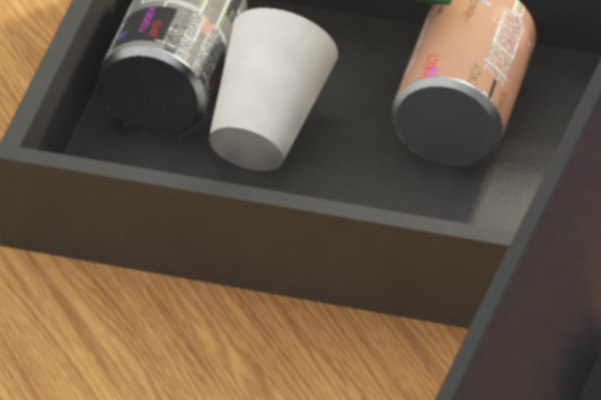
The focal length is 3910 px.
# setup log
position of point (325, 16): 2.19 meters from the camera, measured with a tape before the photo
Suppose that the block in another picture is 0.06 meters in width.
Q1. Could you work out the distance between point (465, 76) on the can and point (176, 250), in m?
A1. 0.18

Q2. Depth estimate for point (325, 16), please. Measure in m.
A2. 2.19

